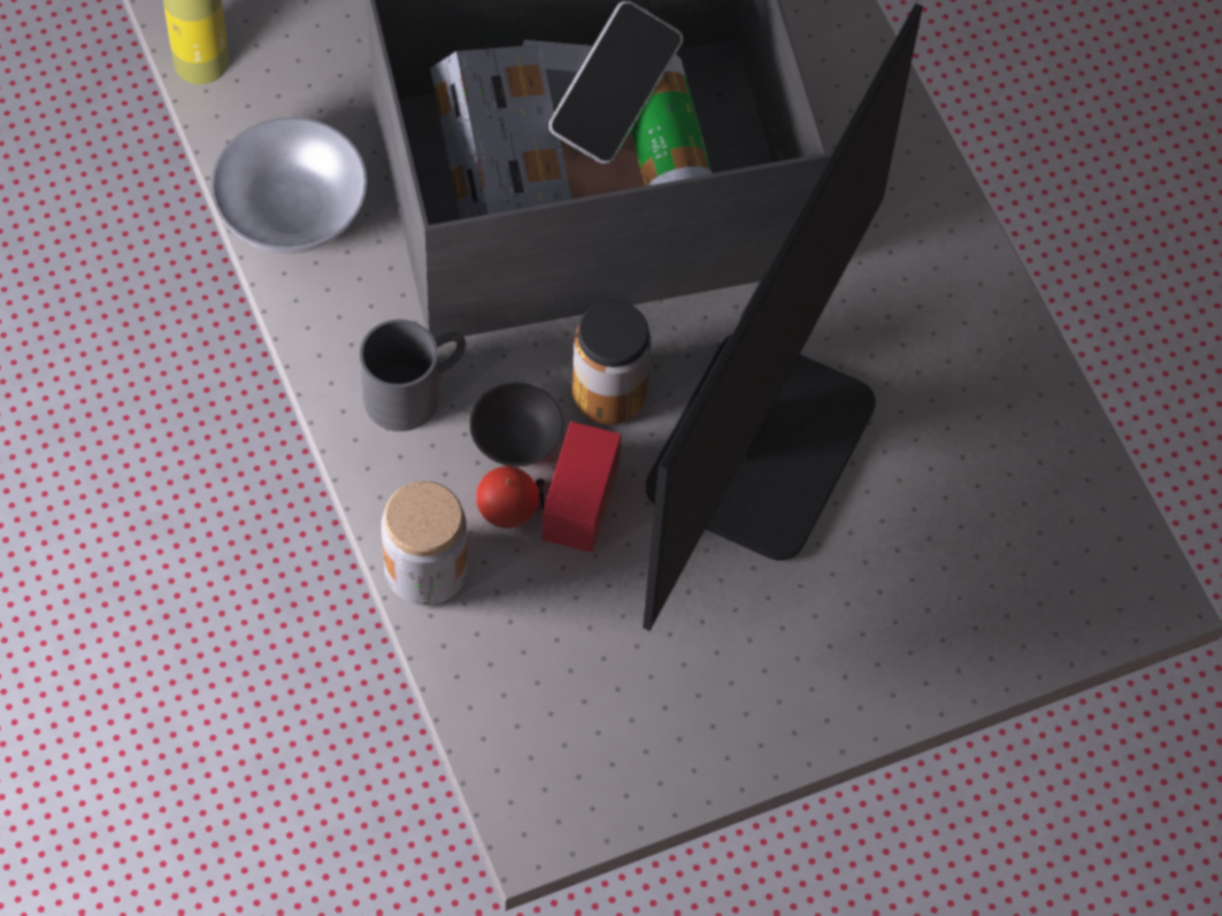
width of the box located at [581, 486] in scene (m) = 0.06
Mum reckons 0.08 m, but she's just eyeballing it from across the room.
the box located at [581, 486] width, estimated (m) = 0.06
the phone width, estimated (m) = 0.07
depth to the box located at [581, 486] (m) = 3.06
